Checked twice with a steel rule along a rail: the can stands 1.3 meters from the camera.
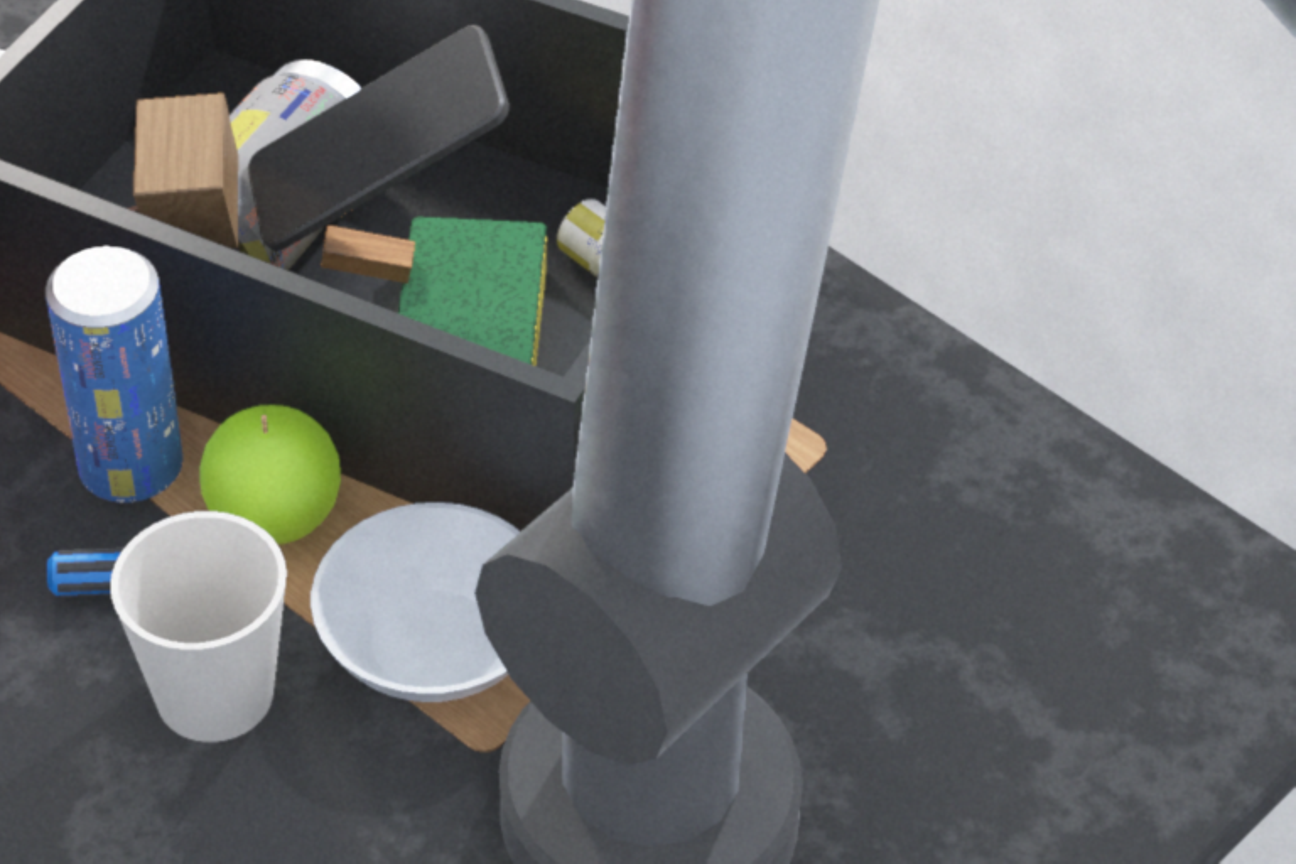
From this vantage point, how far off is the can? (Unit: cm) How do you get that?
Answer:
Distance ≈ 130.0 cm (as stated)
Answer: 130.0 cm
